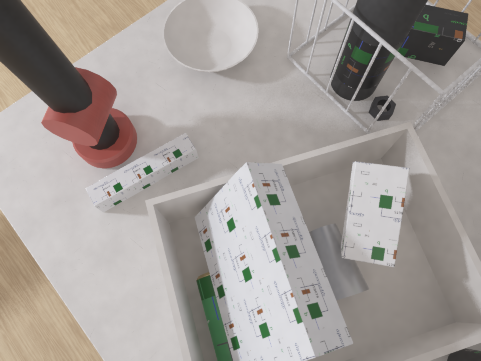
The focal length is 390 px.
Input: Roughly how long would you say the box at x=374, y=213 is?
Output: About 12.3 centimetres
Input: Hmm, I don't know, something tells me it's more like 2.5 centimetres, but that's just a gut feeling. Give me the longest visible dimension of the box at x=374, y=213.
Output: About 12.3 centimetres
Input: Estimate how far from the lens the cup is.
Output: About 55.7 centimetres
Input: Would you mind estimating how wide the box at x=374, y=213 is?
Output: About 6.8 centimetres
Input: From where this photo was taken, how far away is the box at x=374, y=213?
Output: About 48.7 centimetres
